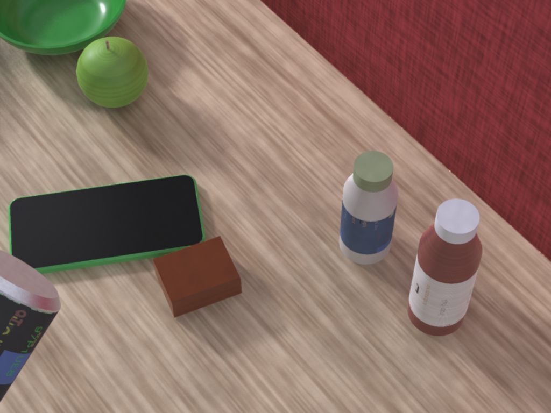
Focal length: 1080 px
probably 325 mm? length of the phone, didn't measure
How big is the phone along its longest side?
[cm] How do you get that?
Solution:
Distance ≈ 90.2 cm
Opposite edges: (9, 238), (201, 211)
Size in the image = √((201 − 9)² + (238 − 211)²) = 194 px
Real size = distance × size in the image ÷ focal length = 90.2 × 194 ÷ 1080 = 16.2 cm
